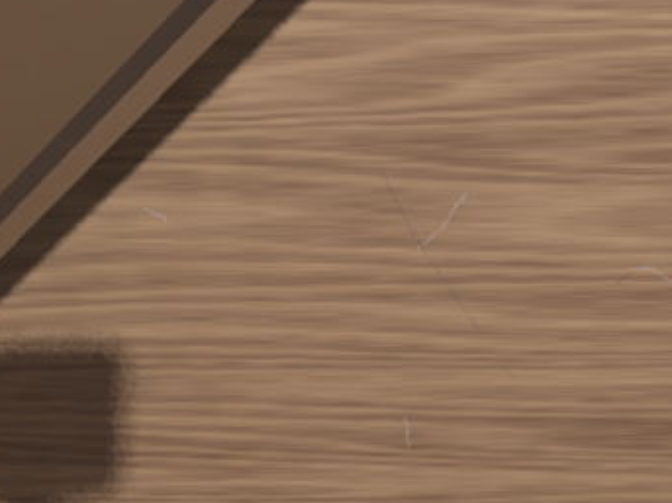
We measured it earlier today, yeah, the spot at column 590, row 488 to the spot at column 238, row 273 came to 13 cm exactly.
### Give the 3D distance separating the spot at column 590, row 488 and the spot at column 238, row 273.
13 cm

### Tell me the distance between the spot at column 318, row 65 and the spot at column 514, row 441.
12.8 cm

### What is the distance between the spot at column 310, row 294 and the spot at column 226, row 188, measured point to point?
3.8 cm

